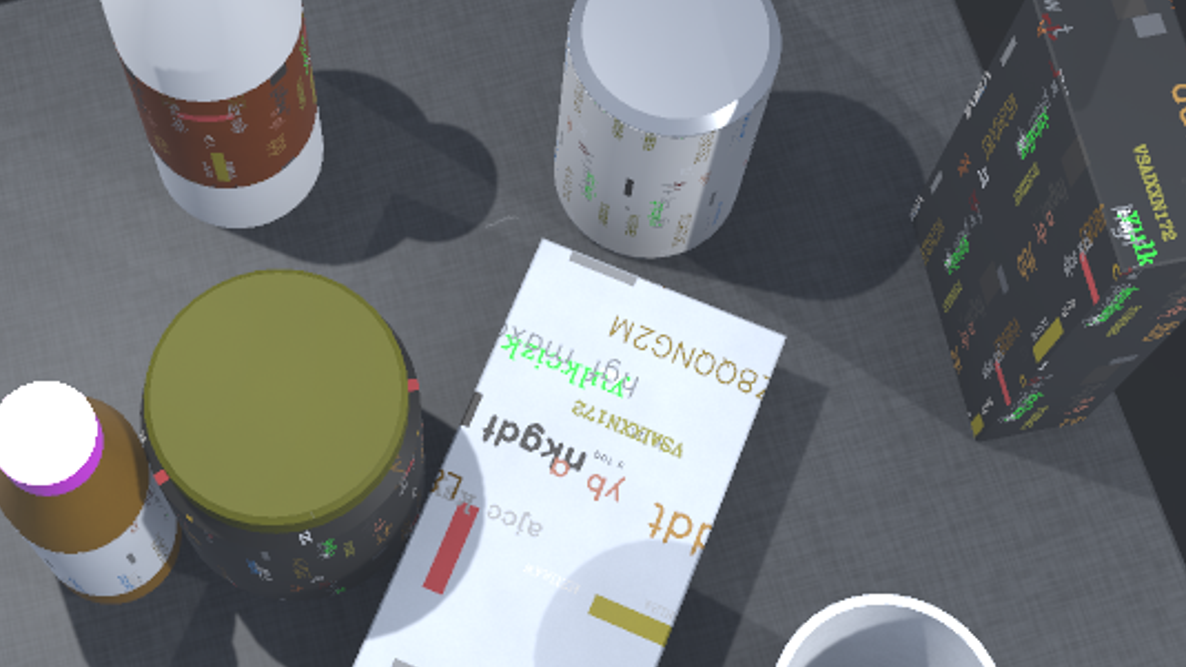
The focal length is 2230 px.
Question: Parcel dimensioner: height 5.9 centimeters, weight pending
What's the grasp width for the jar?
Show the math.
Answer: Depth: about 66.4 cm
Endpoints: (164, 495), (414, 370)
Apparent size = sqrt((414 - 164)^2 + (495 - 370)^2) = 280 px
Real size = depth * apparent size / focal length = 66.4 * 280 / 2230 = 8.3 cm
